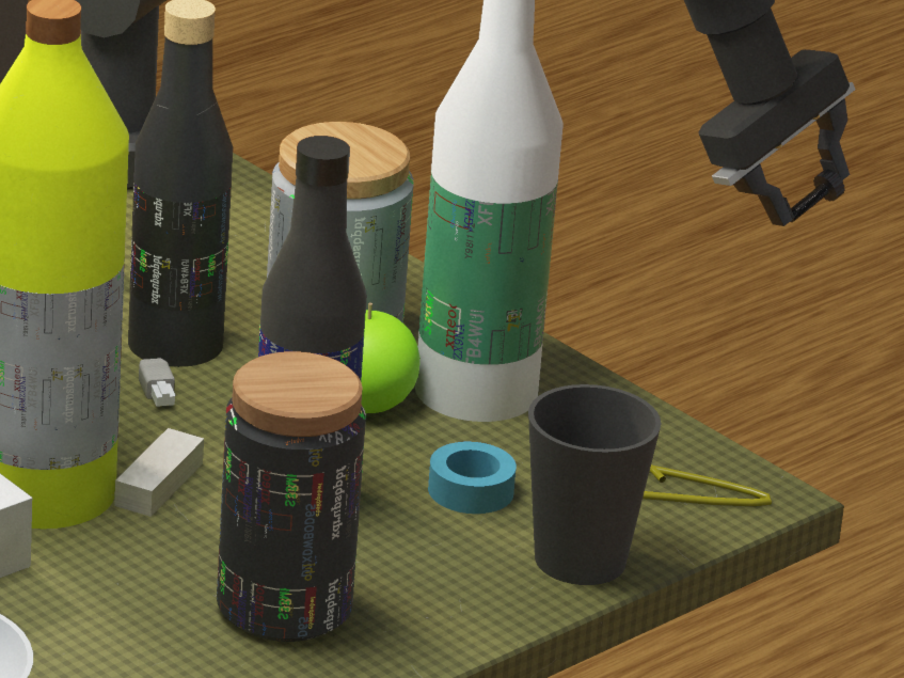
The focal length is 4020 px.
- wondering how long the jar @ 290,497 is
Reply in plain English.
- The longest visible dimension of the jar @ 290,497 is 0.16m.
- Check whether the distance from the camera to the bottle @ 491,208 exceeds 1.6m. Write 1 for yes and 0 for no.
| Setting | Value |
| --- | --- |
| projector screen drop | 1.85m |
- 1.
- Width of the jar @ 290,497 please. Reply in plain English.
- The physical width of the jar @ 290,497 comes out to 0.07m.
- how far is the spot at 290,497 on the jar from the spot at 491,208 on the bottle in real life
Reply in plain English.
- The Euclidean distance from the spot at 491,208 on the bottle to the spot at 290,497 on the jar measures 0.29m.
